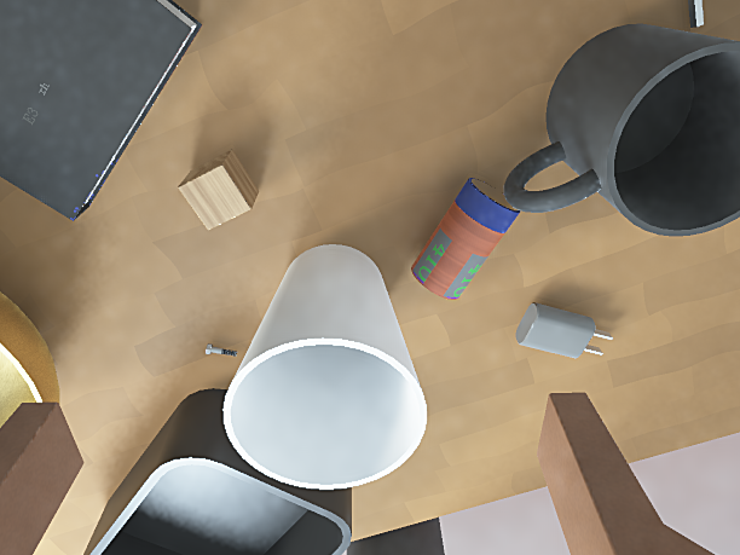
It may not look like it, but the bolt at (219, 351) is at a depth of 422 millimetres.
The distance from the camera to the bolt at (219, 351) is 422 millimetres.
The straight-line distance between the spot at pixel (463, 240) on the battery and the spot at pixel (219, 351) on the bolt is 209 millimetres.
